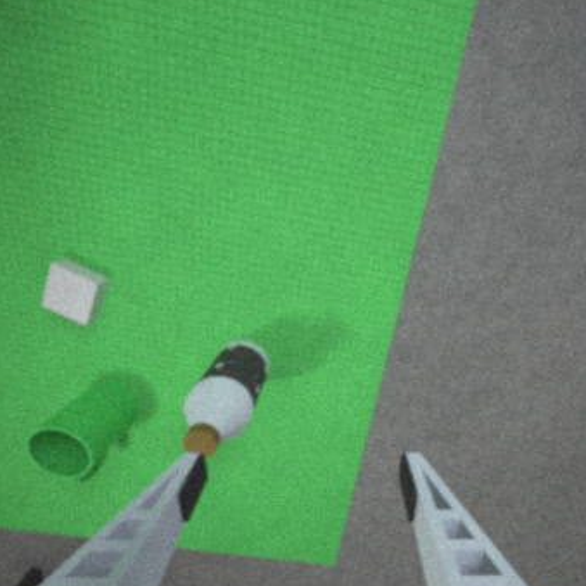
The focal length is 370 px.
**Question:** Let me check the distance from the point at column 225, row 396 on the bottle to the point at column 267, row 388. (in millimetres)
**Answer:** 145 mm

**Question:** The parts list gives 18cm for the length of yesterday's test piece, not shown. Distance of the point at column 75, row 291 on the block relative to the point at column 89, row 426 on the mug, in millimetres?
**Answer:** 155 mm

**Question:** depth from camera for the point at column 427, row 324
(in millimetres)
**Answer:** 1401 mm

